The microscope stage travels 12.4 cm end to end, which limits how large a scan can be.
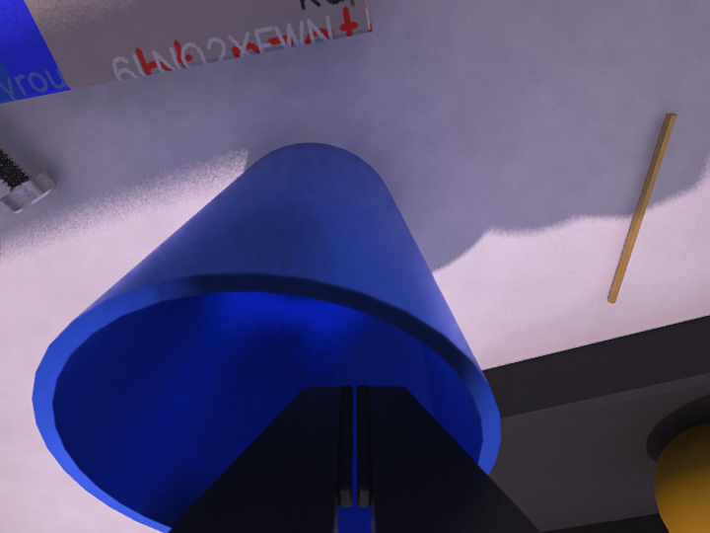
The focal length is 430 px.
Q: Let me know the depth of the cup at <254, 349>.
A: 13.1 cm
